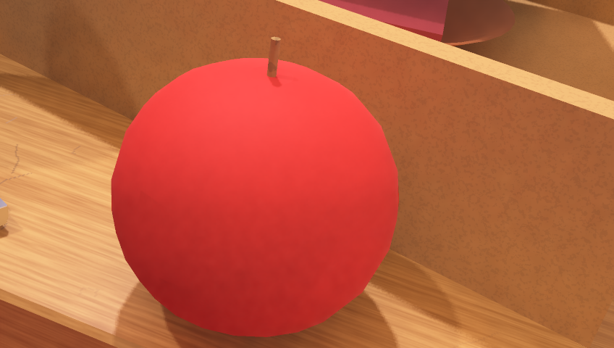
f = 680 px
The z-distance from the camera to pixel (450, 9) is 47.7cm.
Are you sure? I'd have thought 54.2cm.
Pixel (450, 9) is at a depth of 47.7cm.
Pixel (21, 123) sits 28.9cm from the camera.
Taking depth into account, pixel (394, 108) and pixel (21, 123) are 16.3cm apart.
